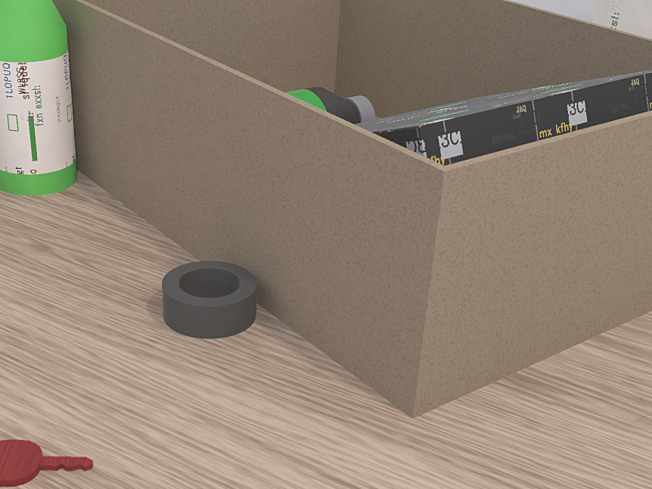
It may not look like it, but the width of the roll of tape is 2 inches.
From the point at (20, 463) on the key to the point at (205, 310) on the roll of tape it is 5 inches.
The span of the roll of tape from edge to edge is 2 inches.
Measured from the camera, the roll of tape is 20 inches away.
